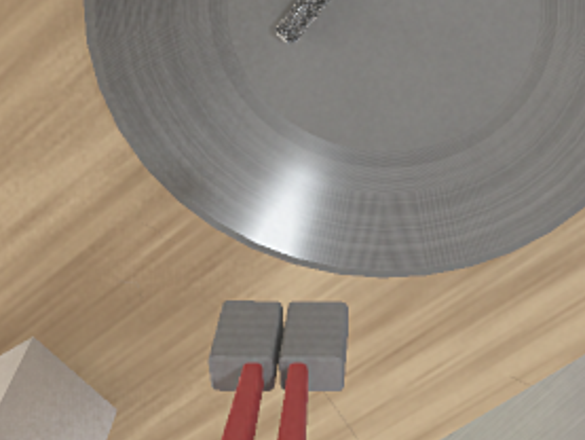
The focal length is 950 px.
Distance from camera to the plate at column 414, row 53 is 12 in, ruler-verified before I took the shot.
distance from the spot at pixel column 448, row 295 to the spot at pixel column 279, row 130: 4 in
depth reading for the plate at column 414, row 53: 12 in
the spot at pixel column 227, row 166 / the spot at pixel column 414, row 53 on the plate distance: 3 in
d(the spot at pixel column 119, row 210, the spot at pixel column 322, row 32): 4 in
